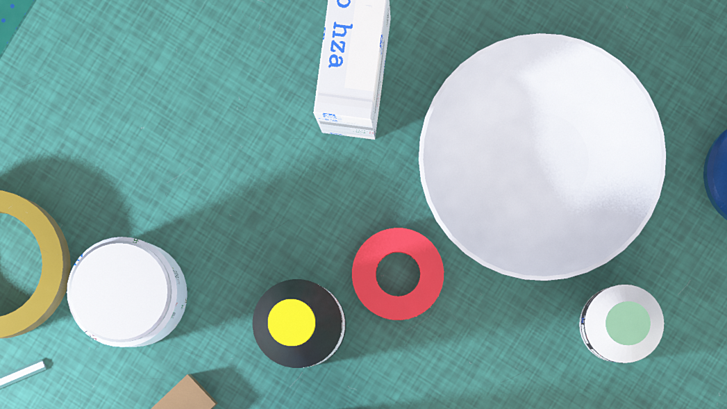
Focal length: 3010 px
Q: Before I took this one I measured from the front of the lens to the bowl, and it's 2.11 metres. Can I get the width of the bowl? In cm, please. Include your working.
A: Depth = 211.0 cm (your figure)
Endpoints: (432, 212), (652, 102)
Apparent size = sqrt((652 - 432)**2 + (212 - 102)**2) = 246 px
True size = depth * apparent size / focal length = 211.0 * 246 / 3010 = 17.2 cm
